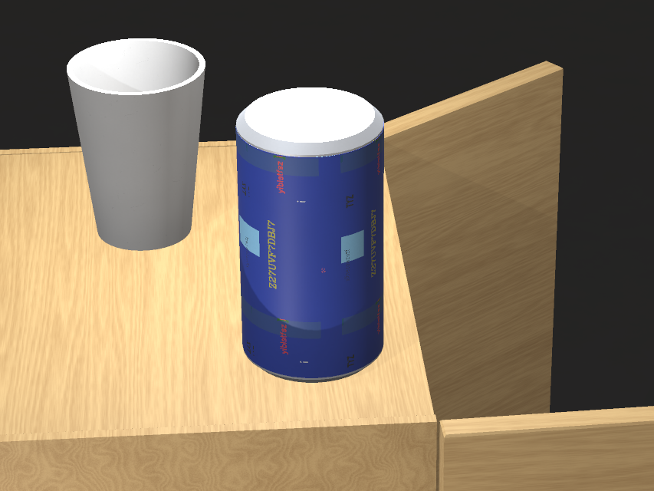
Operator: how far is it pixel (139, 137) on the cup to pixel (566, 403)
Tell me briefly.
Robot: That's roughly 233.9 centimetres.
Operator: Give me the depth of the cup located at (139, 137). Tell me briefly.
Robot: Looks like 118 centimetres.
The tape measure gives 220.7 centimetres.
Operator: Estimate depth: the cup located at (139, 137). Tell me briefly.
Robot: 220.7 centimetres.
